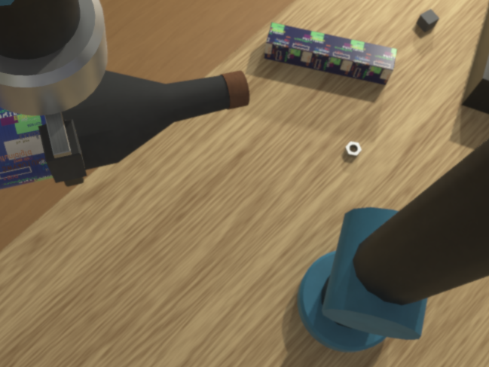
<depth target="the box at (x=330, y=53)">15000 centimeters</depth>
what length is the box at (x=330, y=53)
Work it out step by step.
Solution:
15000 centimeters can't be right, so I'll go by the picture.
Distance ≈ 81.1 cm
Edges: (267, 40), (393, 67)
Size in the image = sqrt((393 - 267)^2 + (67 - 40)^2) = 129 px
Focal length ≈ 560 px
True size = distance * size in the image / focal length = 81.1 * 129 / 560 = 18.7 cm
